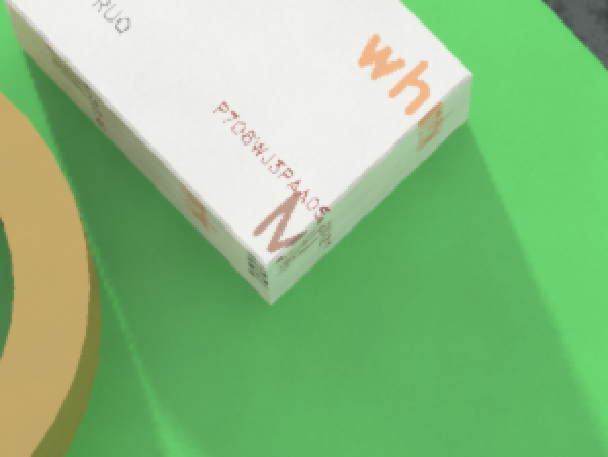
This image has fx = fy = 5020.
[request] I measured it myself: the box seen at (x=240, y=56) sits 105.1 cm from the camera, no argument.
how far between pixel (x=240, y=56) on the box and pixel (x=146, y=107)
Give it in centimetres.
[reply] ~2.2 cm
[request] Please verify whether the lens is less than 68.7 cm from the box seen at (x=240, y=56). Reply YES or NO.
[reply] NO
